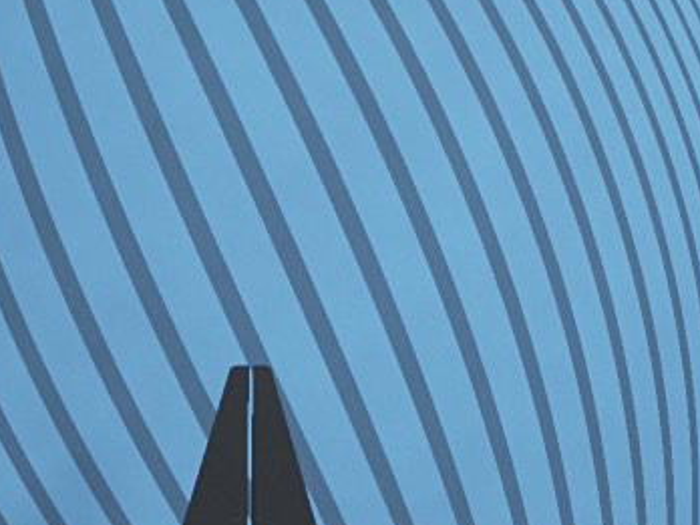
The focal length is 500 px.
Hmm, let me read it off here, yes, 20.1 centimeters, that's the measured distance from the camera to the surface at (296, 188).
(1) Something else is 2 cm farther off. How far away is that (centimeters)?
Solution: 22.1 cm
